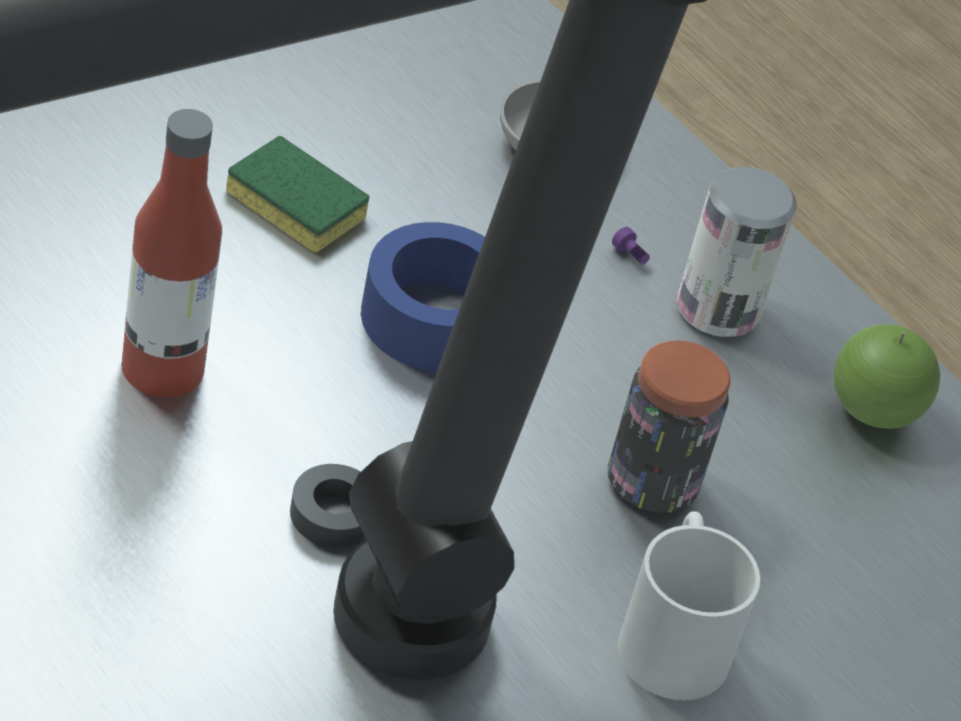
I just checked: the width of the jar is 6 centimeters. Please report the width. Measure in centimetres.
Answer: 6 centimeters
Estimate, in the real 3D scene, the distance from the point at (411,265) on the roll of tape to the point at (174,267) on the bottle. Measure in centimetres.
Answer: 22 centimeters
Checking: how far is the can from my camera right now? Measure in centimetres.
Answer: 178 centimeters
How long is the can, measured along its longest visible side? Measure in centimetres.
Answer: 12 centimeters
